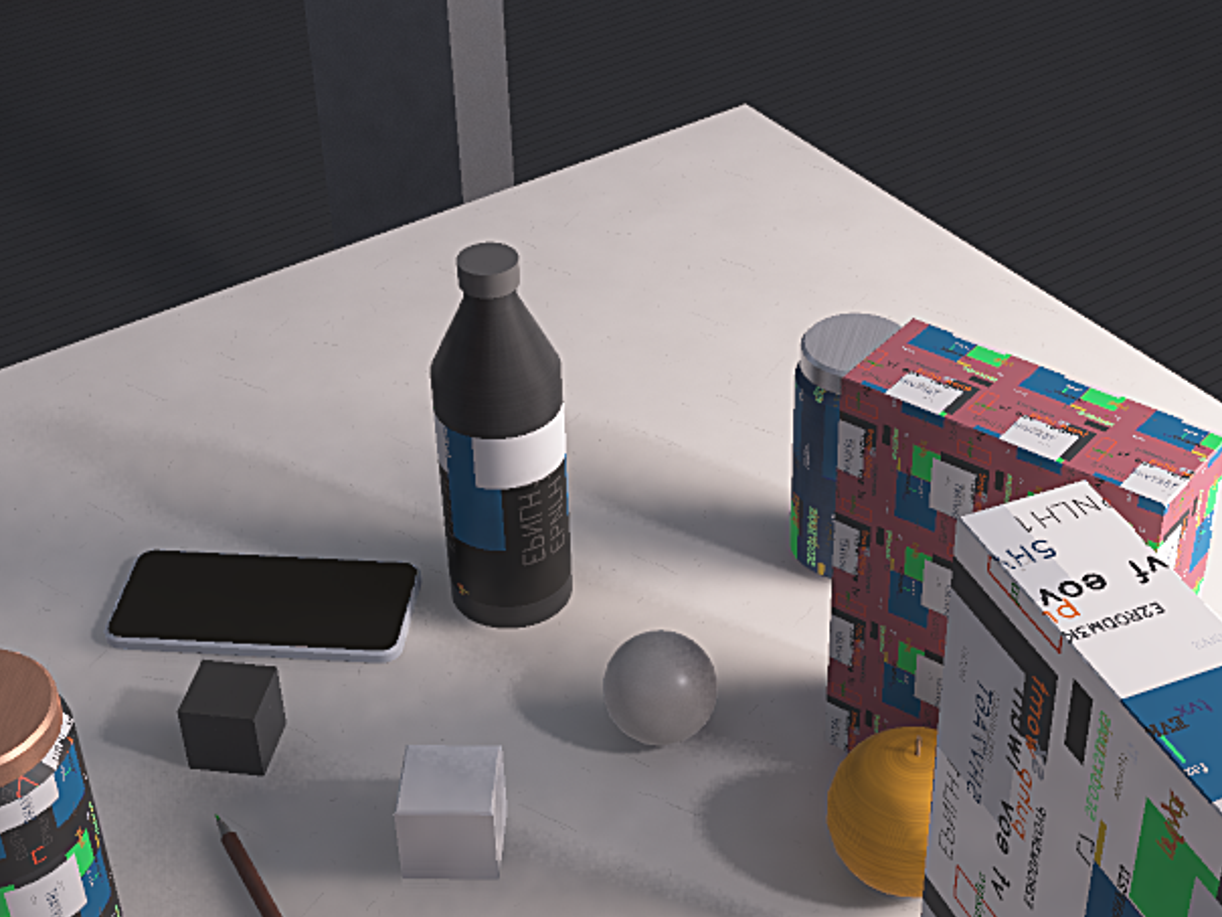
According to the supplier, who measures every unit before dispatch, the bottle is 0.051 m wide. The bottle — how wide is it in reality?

0.051 m

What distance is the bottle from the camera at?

0.897 m.

